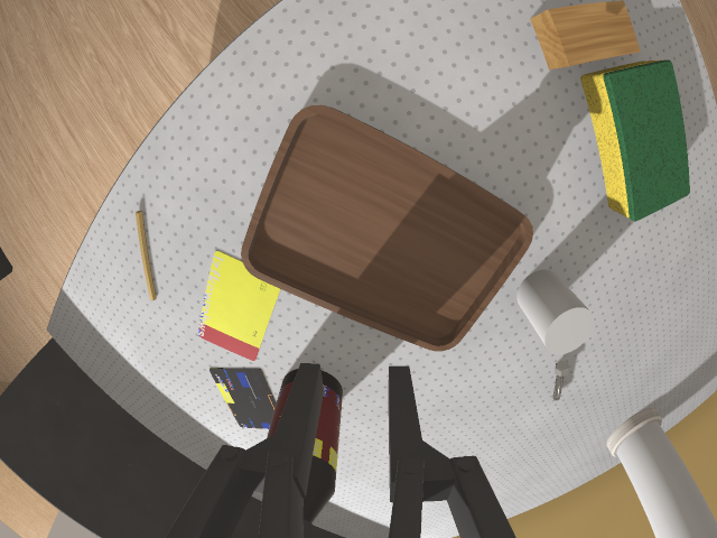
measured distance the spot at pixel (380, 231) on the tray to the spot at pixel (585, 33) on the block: 176 millimeters.
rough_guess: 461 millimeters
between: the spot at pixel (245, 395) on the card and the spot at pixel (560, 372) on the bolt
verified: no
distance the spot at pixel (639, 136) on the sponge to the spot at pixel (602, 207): 65 millimeters.
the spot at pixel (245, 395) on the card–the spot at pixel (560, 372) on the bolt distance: 286 millimeters.
